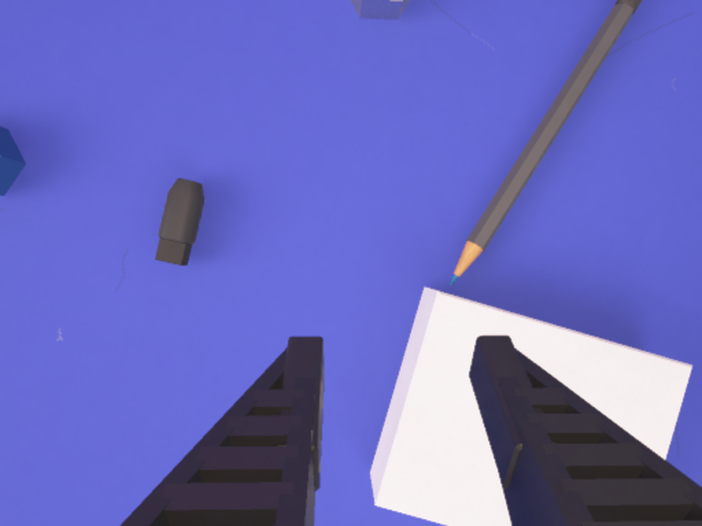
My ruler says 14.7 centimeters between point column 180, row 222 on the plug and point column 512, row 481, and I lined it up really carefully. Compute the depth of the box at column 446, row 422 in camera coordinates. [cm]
16.4 centimeters.

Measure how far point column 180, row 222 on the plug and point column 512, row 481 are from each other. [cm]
14.7 centimeters.

